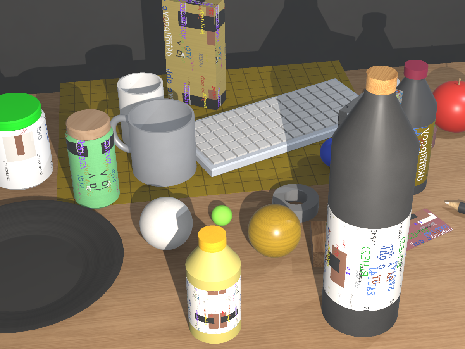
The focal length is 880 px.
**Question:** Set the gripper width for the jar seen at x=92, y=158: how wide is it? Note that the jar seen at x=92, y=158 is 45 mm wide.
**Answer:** 45 mm

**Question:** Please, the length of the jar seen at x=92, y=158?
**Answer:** 100 mm

